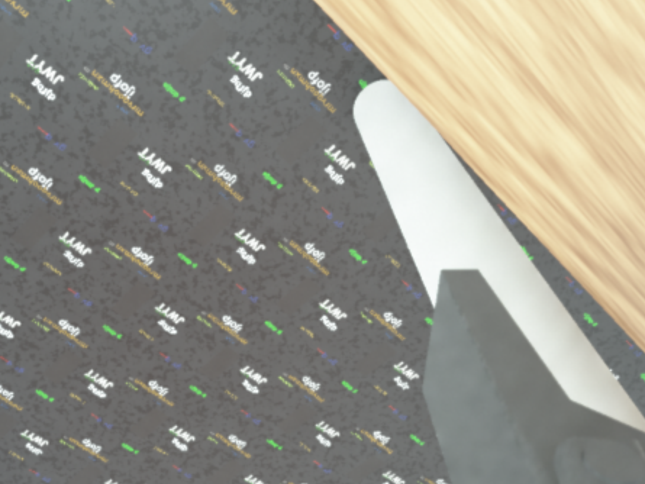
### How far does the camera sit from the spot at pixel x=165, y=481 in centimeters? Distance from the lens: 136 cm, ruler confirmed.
136cm.

